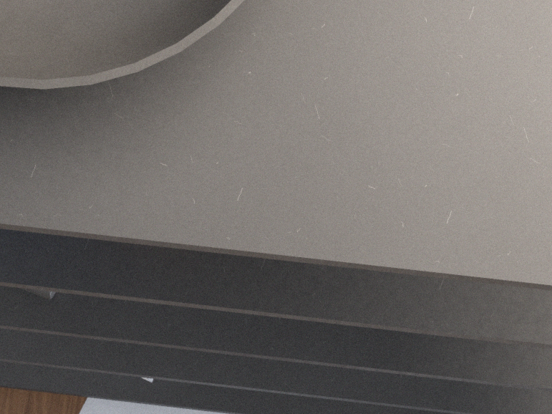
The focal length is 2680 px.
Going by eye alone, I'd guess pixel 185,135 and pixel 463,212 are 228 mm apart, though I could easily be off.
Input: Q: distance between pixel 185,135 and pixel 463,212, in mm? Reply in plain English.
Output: Roughly 94 mm.
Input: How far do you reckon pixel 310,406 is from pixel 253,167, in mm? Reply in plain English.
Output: I'd say 609 mm.
